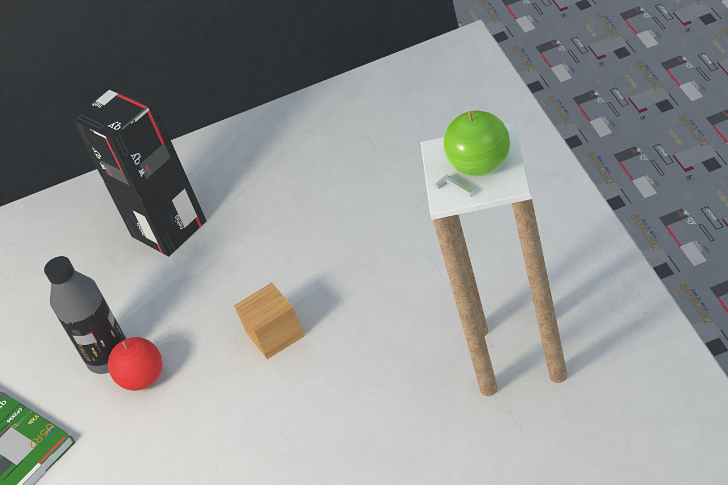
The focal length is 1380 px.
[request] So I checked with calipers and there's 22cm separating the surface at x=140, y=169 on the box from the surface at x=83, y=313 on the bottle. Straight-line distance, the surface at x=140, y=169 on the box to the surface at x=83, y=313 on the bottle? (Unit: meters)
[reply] 0.22 m
